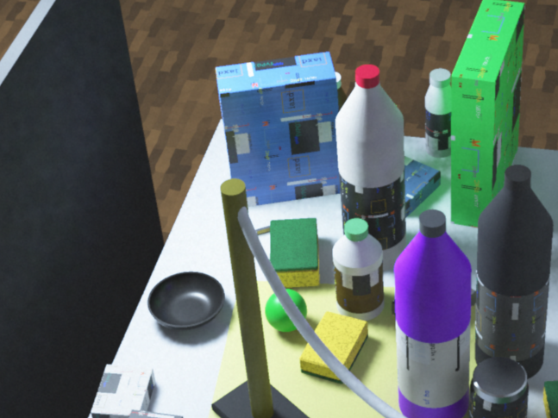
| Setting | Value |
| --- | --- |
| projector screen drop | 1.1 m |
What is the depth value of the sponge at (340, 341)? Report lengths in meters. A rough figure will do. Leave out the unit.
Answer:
1.8
